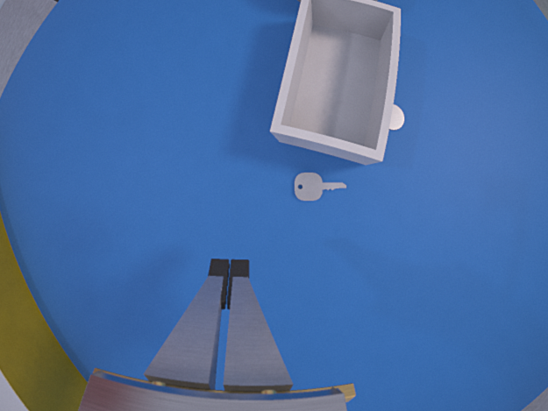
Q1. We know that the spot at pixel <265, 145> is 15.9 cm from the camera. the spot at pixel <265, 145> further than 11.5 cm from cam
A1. Yes.

